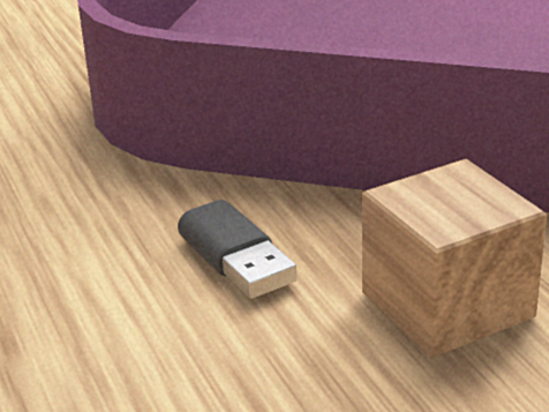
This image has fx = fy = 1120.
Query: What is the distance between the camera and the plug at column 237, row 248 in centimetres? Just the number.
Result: 24.7
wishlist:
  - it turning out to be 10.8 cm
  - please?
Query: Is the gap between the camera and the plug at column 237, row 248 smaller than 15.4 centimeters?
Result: No.
